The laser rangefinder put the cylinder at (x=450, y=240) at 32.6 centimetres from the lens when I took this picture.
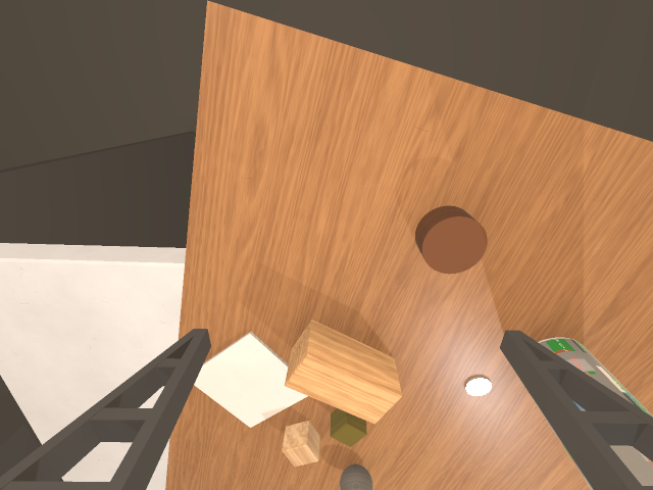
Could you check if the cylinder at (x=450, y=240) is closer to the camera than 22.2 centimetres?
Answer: No
